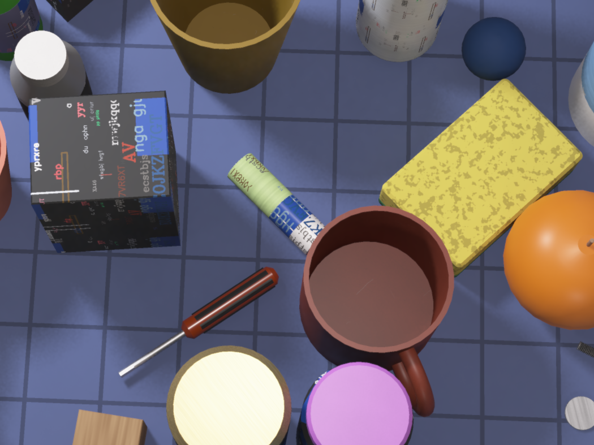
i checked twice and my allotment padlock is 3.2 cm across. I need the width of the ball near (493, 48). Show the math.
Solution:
Depth ≈ 93.5 cm
Edge pixels: (471, 26), (516, 71)
Size in the image = √((516 - 471)² + (71 - 26)²) = 64 px
Focal length ≈ 1510 px
Physical size = depth · size in the image / focal length = 93.5 · 64 / 1510 = 4.0 cm
